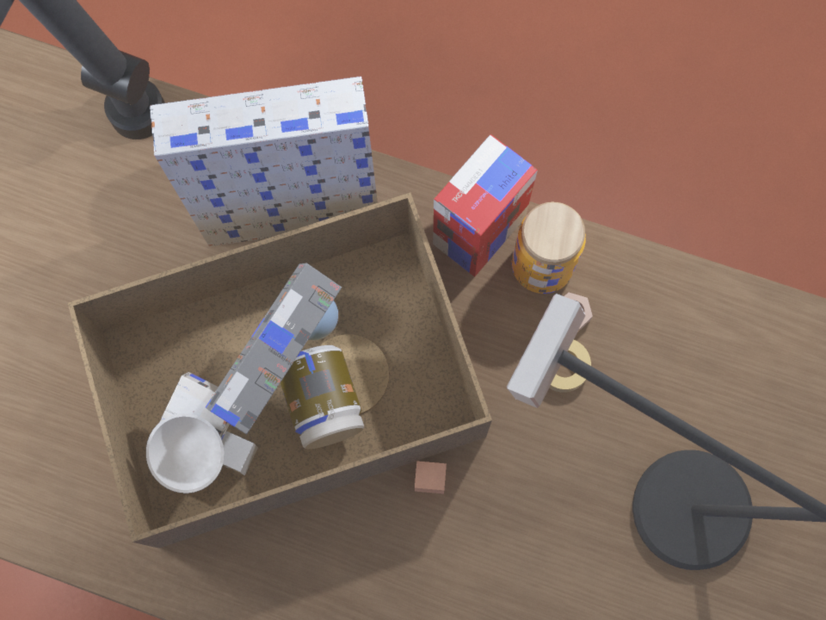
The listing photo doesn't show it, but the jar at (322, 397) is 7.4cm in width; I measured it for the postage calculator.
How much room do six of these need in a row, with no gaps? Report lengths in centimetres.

It works out to 44.4cm.

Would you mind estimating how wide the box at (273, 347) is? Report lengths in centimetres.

4.9cm wide.

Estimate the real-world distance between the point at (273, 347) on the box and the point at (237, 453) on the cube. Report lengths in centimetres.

Straight line: 14cm.

